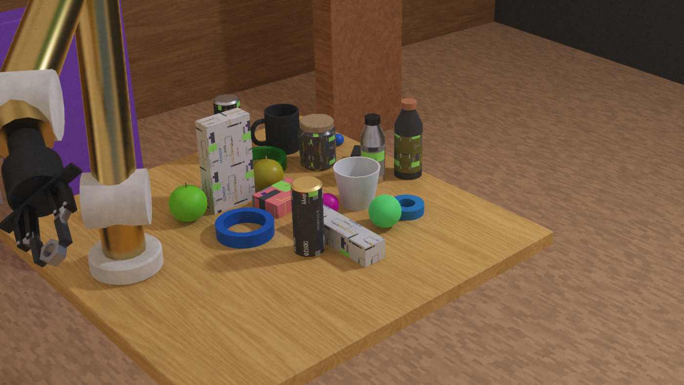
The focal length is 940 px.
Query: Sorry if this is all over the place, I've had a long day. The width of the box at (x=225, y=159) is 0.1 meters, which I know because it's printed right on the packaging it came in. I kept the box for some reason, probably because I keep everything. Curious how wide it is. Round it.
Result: 0.1 meters
